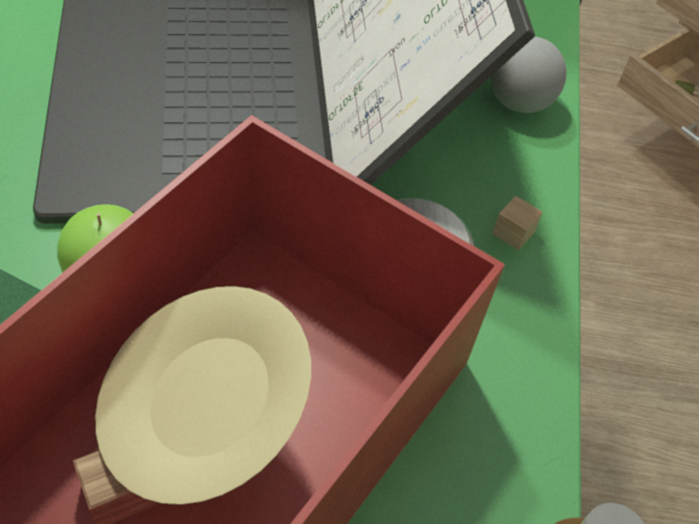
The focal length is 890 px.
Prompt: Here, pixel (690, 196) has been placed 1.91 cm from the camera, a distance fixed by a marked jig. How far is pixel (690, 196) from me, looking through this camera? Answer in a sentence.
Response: About 1.91 m, going by the photo. Is 1.91 cm a typo?

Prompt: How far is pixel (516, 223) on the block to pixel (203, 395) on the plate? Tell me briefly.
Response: roughly 0.29 m

